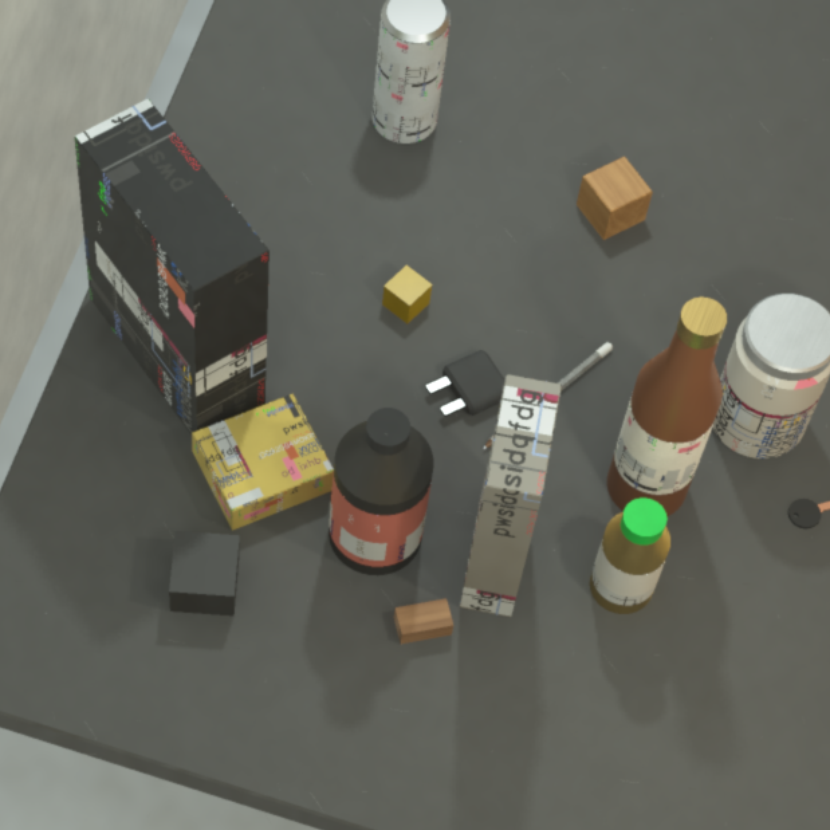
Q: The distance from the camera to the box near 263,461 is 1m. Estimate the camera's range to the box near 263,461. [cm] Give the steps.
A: Depth = 100.0 cm, as given
So the depth is 100.0 cm.
